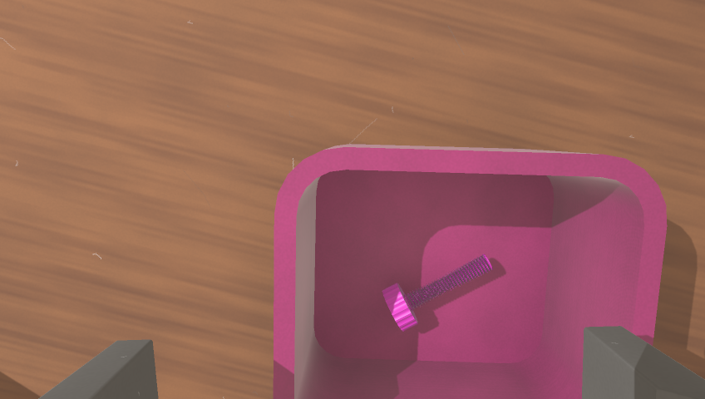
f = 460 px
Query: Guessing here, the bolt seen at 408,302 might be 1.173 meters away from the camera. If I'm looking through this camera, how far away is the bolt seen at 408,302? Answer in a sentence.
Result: The distance between the lens and the bolt seen at 408,302 is 0.195 meters.
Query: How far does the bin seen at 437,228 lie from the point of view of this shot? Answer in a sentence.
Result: The depth of the bin seen at 437,228 is 0.204 meters.
